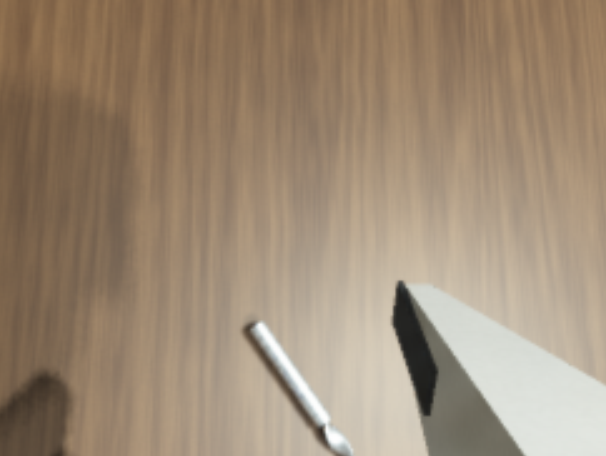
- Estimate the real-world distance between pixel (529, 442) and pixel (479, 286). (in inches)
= 5.2
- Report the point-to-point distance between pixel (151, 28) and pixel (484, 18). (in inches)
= 3.5
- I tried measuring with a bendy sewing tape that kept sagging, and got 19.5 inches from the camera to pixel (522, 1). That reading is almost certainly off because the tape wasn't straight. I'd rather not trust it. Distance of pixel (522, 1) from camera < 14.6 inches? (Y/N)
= Y
